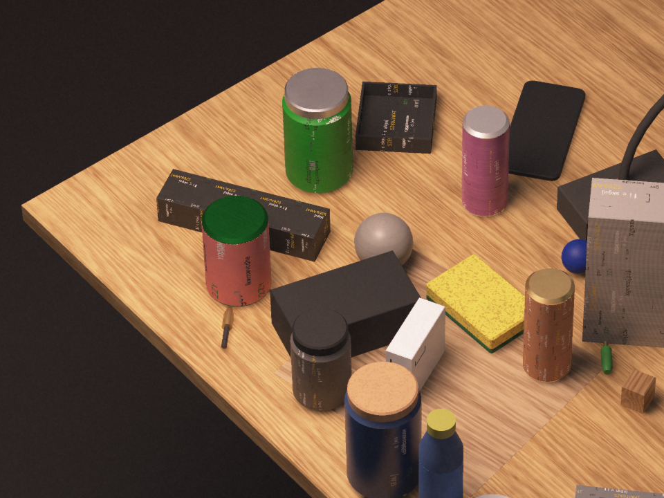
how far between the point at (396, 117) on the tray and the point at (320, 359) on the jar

47 cm

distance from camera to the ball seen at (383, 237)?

368 cm

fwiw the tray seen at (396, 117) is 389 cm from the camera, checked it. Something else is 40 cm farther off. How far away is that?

429 cm

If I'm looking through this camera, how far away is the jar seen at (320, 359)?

352 cm

